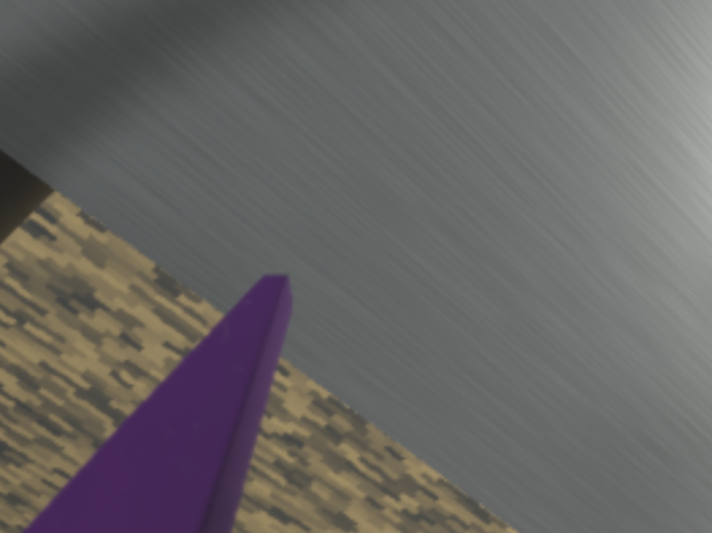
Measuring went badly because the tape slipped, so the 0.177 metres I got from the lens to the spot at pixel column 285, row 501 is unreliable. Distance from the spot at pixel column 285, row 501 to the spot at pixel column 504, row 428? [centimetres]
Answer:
Approximately 138.8 cm.
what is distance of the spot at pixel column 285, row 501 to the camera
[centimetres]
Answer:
Approximately 170.4 cm.
